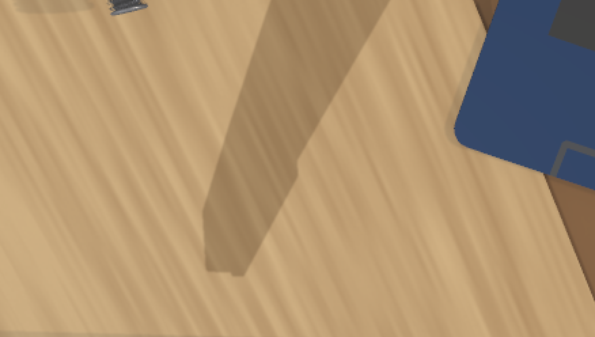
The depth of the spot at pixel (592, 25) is 129 millimeters.
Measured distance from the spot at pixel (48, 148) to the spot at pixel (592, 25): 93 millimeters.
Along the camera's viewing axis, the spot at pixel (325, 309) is 147 millimeters out.
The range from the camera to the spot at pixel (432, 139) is 138 millimeters.
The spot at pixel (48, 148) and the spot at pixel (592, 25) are 93 millimeters apart.
